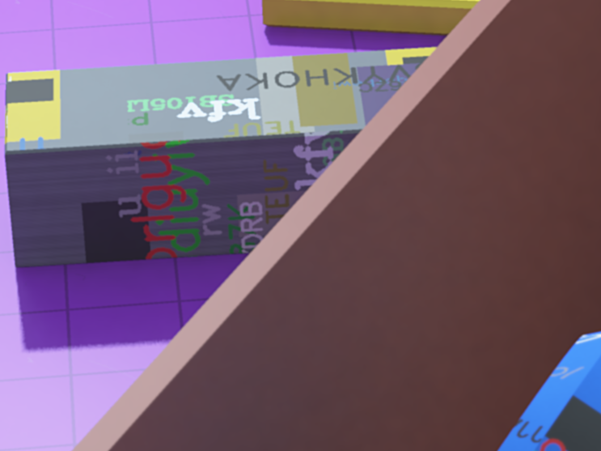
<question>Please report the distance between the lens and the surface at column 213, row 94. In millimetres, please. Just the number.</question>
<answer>1030</answer>
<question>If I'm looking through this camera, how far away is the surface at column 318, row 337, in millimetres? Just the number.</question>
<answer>755</answer>
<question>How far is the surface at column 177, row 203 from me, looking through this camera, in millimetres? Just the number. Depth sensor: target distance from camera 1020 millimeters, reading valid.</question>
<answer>1020</answer>
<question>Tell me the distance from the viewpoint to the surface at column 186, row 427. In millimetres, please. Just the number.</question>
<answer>703</answer>
